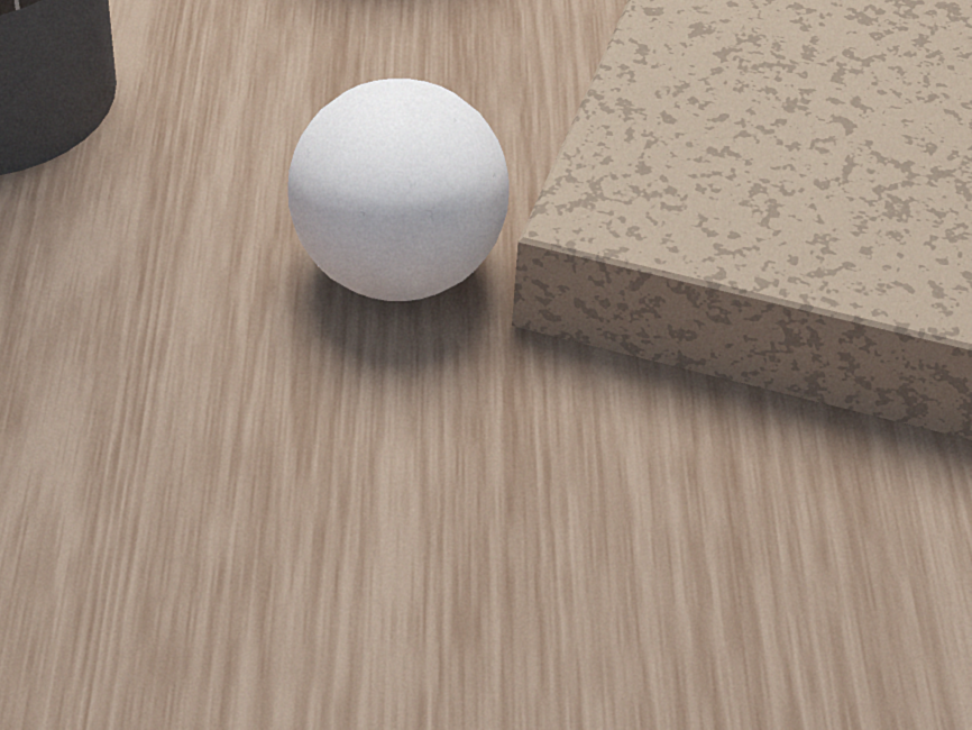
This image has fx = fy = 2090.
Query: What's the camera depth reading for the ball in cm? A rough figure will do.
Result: 38 cm
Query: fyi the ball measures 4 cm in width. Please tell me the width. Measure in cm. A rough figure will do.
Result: 4 cm
